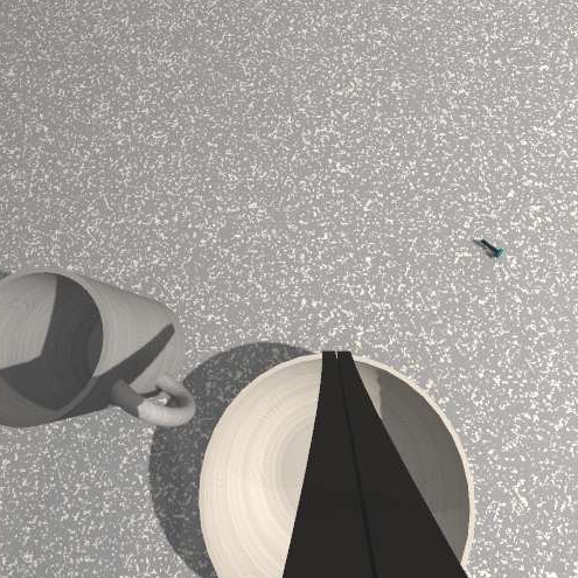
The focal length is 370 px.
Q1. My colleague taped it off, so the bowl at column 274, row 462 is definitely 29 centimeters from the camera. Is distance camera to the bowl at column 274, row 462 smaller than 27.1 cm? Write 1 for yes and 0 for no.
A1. 0

